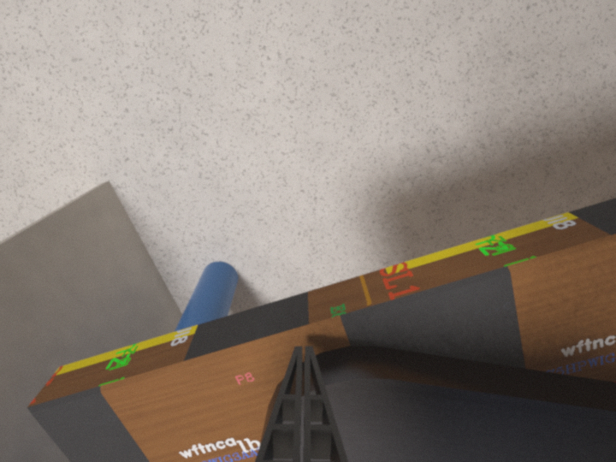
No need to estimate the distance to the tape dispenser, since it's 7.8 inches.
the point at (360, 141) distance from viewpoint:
34.4 inches
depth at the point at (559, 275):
6 inches
